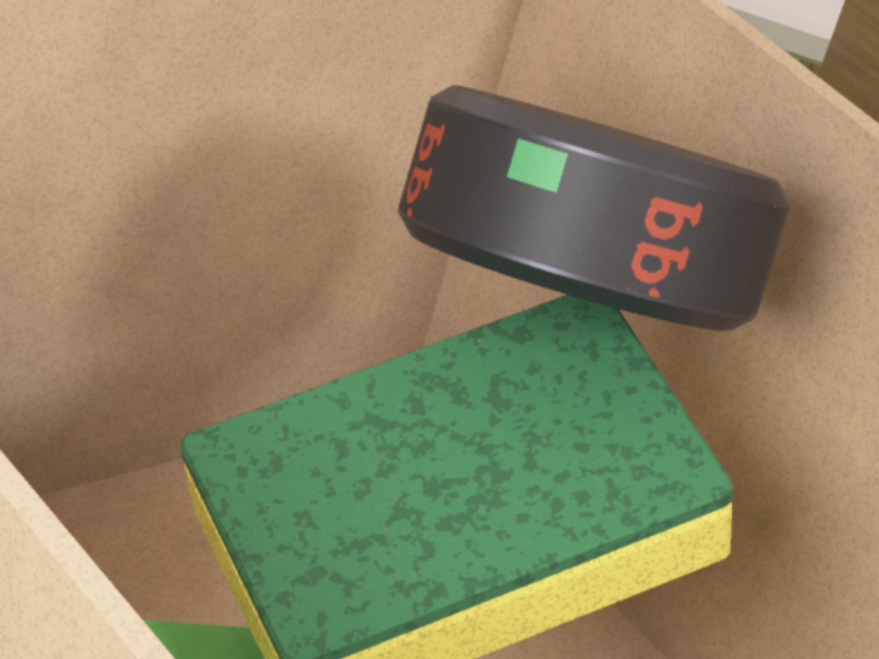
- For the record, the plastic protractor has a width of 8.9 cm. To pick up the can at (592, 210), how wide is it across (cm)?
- 3.6 cm
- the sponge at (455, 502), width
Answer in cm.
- Somewhere near 7.1 cm.
